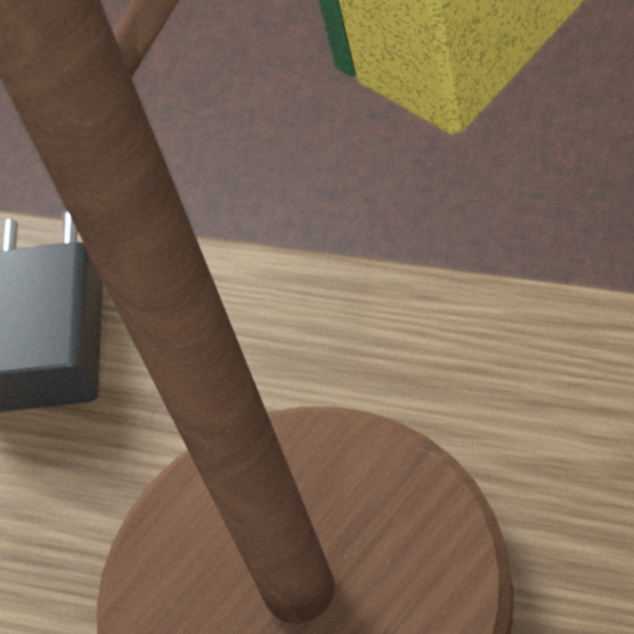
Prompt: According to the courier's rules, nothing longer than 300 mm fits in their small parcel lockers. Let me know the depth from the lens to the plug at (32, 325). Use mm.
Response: 496 mm

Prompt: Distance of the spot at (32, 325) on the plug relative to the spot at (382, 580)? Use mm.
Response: 127 mm

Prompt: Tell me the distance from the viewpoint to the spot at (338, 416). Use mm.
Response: 474 mm

